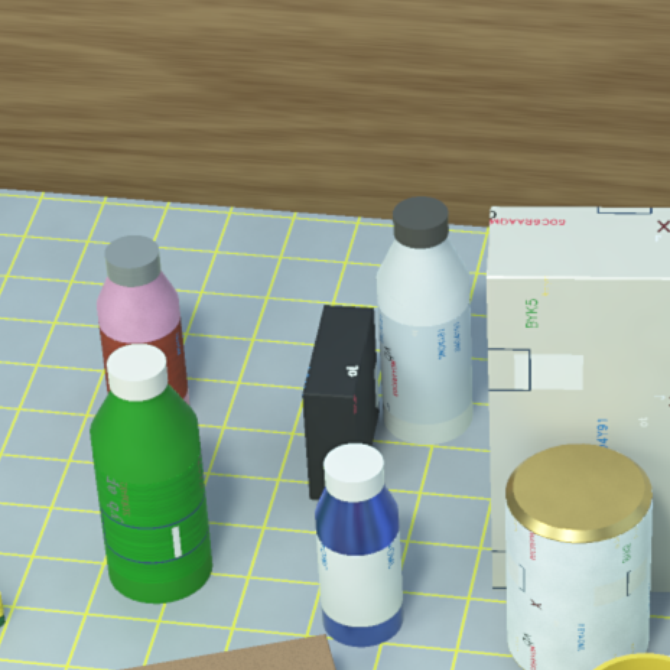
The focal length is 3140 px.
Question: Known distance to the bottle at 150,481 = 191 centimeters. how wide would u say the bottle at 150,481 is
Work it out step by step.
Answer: Distance from the camera ~ 191.0 cm (given)
Edges: (95, 480), (203, 467)
Size in pixels = sqrt((203 - 95)**2 + (480 - 467)**2) = 109 px
Real size = distance from the camera * size in pixels / focal length = 191.0 * 109 / 3140 = 6.6 cm
